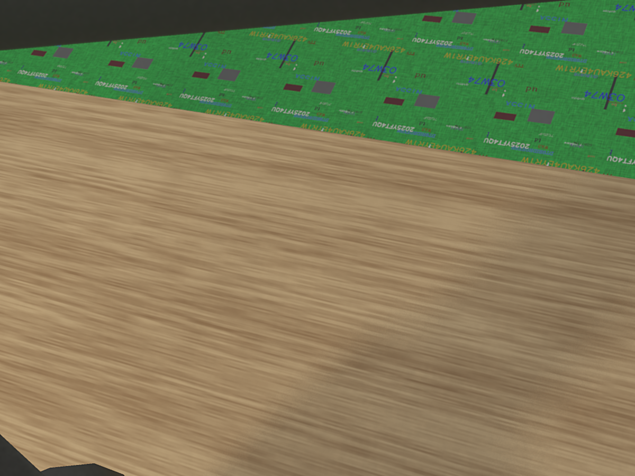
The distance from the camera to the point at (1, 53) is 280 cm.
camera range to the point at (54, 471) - 56.8 cm
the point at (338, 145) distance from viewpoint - 87.6 cm
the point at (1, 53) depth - 280 cm
